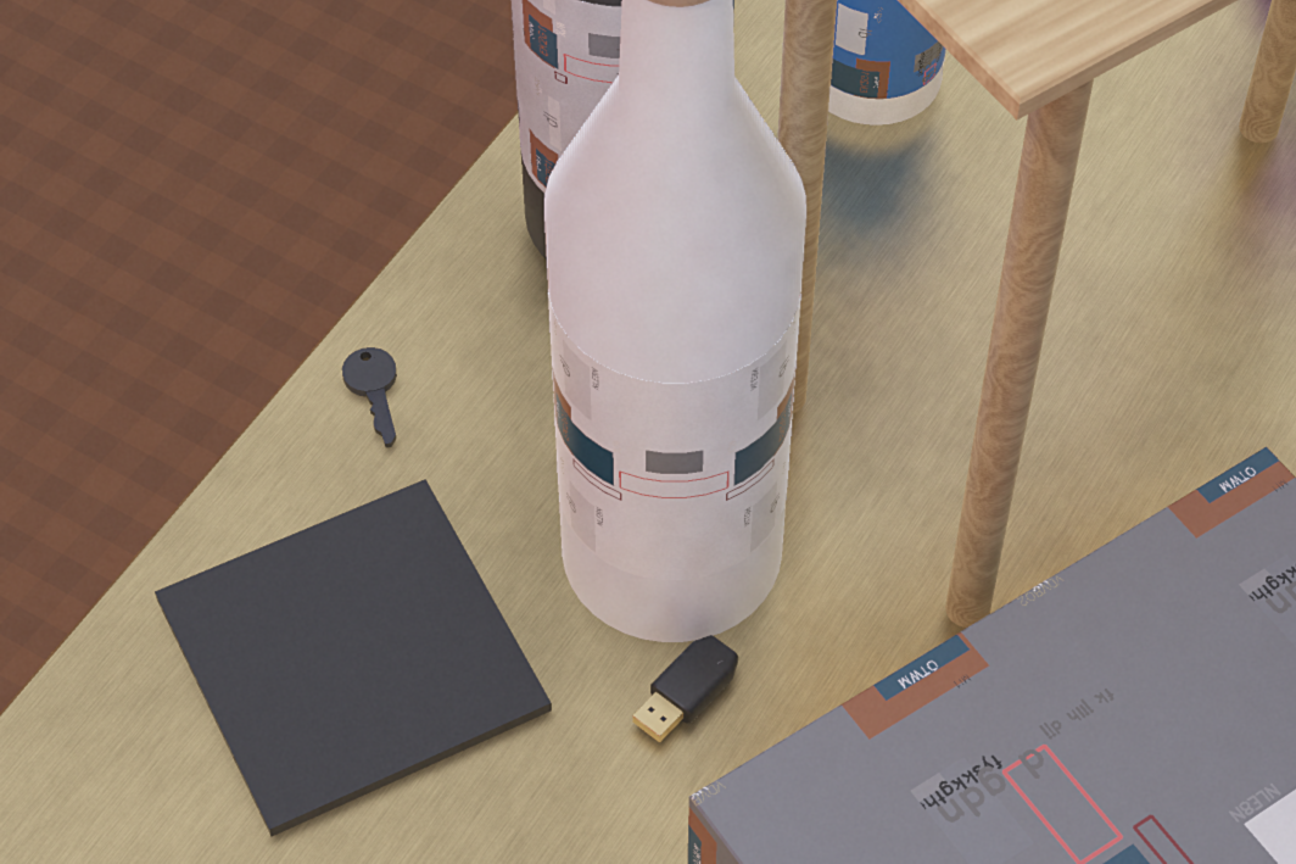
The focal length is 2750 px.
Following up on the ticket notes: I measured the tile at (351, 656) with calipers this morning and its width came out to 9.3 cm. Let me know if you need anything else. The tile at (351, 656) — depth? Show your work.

True span ≈ 9.3 cm, as given
Opposite edges: (212, 714), (487, 590)
Span in pixels = √((487 − 212)² + (714 − 590)²) = 302 px
Distance from the camera = focal length × true span ÷ span in pixels = 2750 × 9.3 ÷ 302 = 84.7 cm
